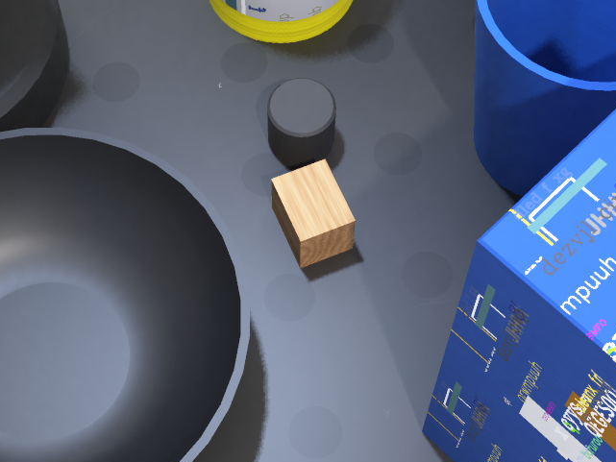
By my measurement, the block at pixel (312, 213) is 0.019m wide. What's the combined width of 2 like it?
0.038m
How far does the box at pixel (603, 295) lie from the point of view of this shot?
about 0.247m
